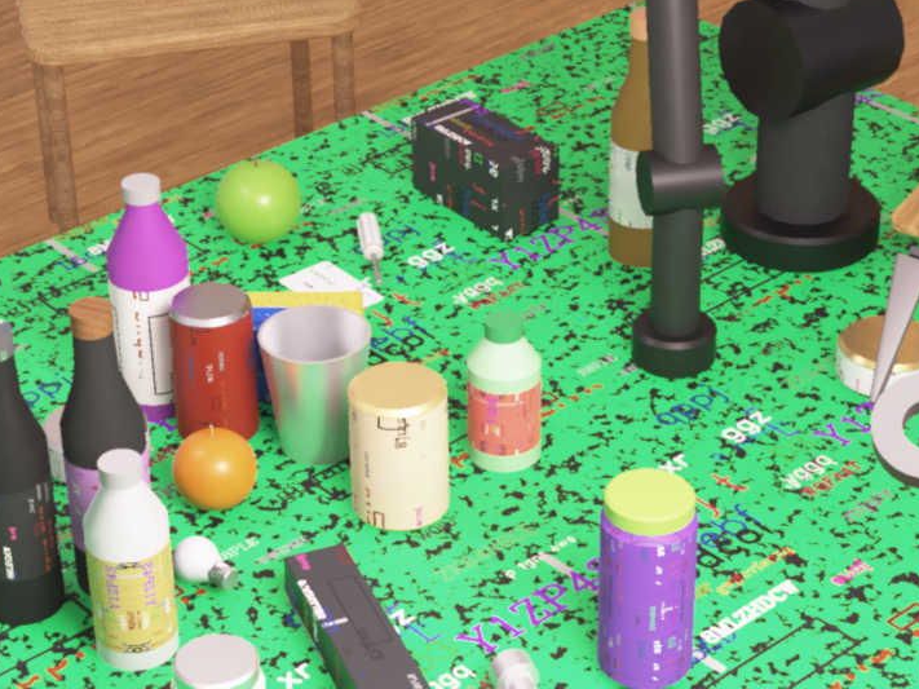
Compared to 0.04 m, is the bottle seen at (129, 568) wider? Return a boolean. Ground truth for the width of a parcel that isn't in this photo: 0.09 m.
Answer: true
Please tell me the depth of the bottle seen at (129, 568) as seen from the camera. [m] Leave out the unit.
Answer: 1.68
